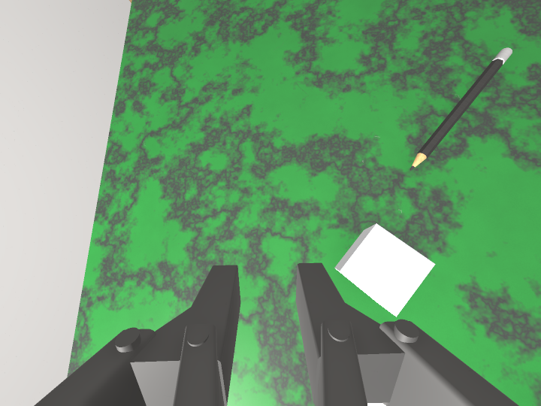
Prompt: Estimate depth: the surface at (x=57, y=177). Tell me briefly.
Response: Roughly 0.409 meters from the viewpoint.

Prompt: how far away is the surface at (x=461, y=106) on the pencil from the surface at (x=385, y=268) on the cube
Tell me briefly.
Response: Around 0.157 meters.

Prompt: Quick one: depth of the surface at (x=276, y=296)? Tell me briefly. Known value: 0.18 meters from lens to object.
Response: It's 0.18 meters away.

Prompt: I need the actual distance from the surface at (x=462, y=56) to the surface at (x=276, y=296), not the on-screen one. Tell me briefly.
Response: 0.273 meters

